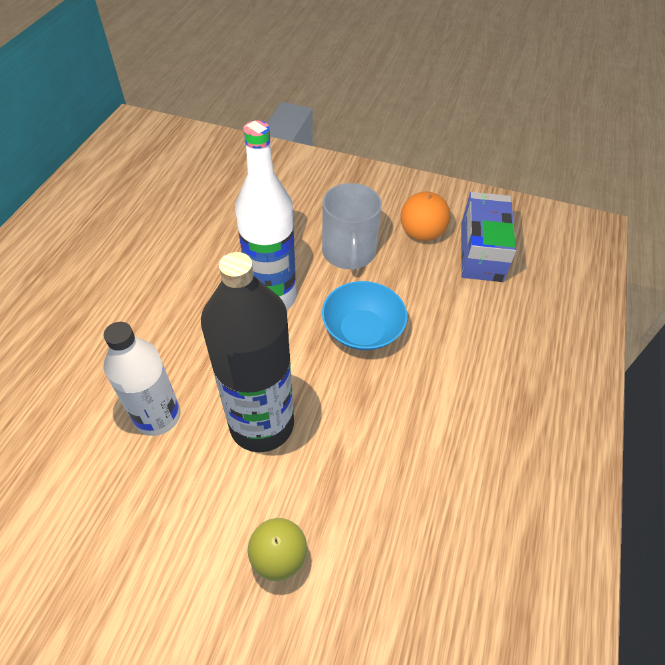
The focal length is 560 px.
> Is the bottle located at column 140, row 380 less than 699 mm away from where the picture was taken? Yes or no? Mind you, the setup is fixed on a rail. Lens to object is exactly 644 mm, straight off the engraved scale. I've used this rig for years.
Yes
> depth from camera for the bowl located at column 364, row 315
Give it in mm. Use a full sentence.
The z-distance from the camera to the bowl located at column 364, row 315 is 871 mm.
